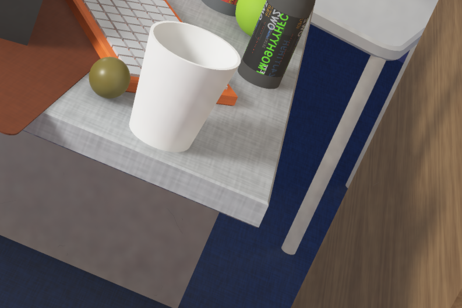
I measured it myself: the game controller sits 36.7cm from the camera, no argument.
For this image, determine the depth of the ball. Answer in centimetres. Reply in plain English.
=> The ball sits about 125.2 centimeters away.
